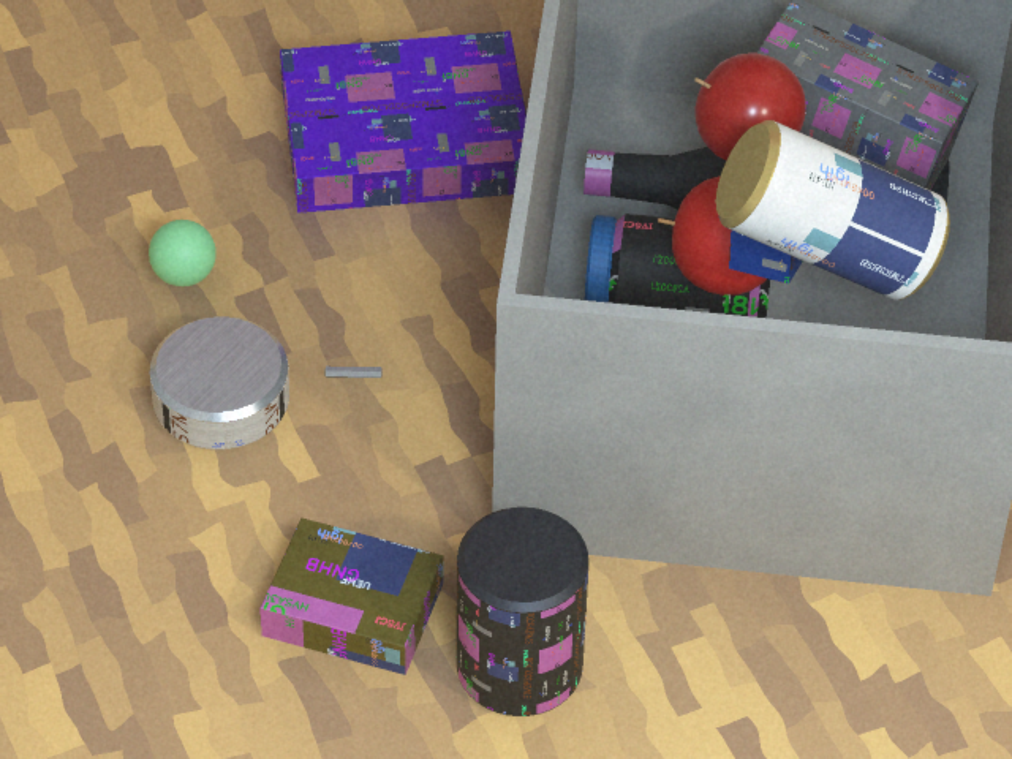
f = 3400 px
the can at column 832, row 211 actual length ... 0.13 m
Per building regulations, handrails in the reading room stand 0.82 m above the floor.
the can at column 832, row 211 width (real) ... 0.06 m
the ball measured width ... 0.04 m
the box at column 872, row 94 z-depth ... 2.09 m
